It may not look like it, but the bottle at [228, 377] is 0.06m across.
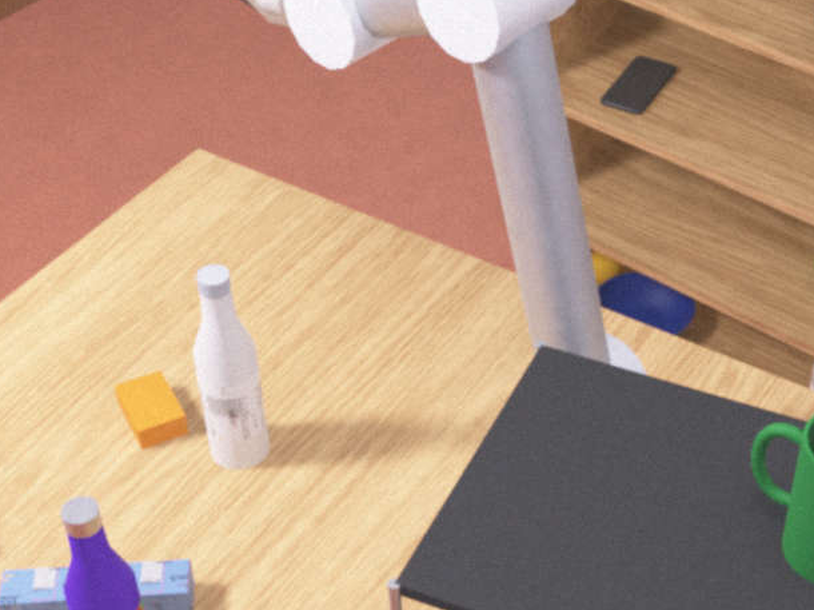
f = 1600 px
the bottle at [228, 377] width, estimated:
0.06m.
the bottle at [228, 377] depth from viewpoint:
1.57m.
